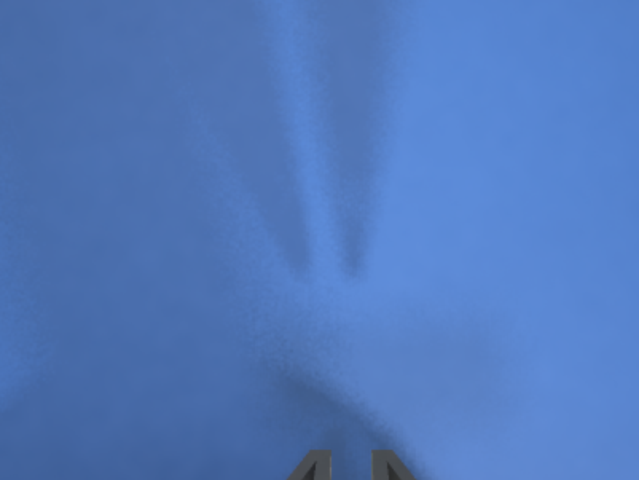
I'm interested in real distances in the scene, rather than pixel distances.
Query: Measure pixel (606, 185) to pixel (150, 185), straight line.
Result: ~13 cm
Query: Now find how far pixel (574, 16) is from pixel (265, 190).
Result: ~9.8 cm
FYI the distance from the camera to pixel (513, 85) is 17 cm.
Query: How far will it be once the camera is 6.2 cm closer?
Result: 10.8 cm
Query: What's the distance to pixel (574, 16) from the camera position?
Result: ~16.7 cm
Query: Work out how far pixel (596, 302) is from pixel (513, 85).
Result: ~6.8 cm
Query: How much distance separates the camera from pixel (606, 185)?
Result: ~17 cm
